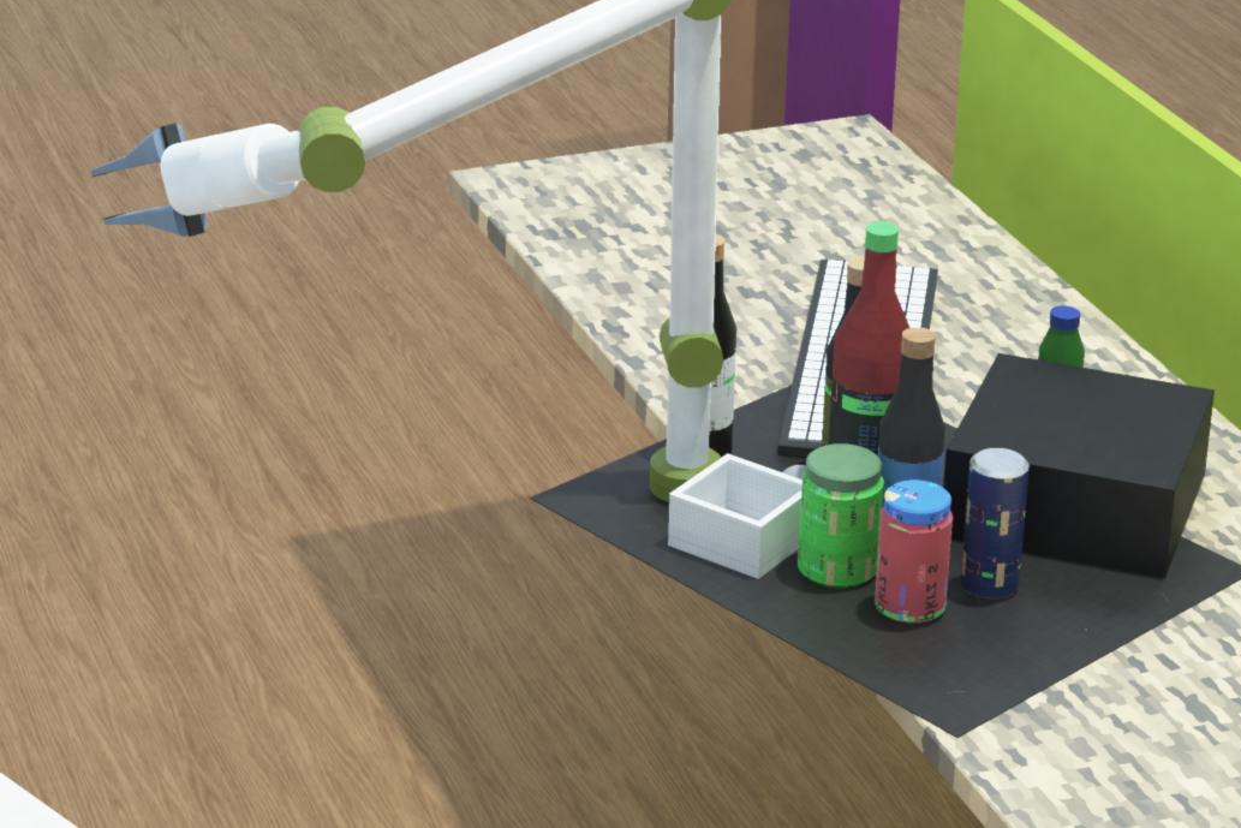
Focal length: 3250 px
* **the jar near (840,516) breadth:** 7 centimetres
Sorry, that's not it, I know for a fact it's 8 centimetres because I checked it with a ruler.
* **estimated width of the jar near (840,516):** 8 centimetres
